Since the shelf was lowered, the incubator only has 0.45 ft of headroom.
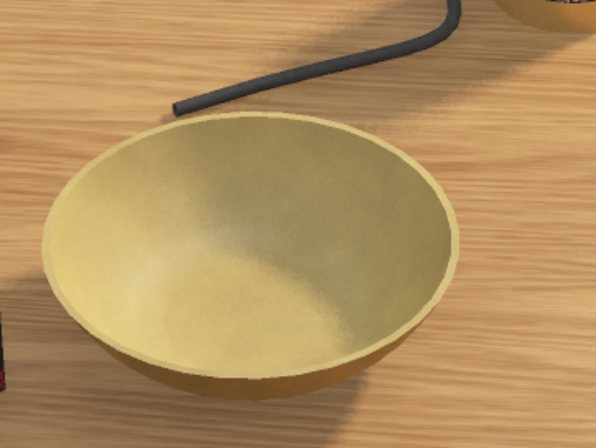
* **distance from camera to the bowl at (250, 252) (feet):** 5
